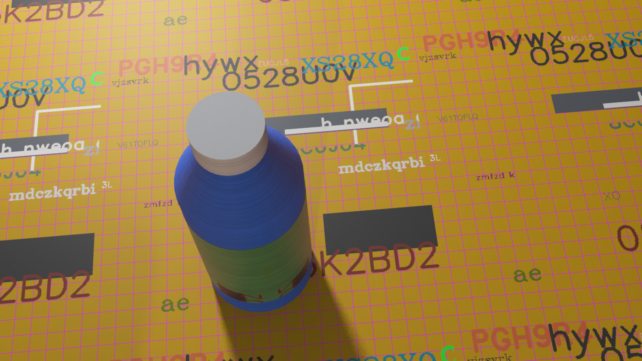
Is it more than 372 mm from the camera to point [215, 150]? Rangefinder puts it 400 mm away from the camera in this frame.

Yep

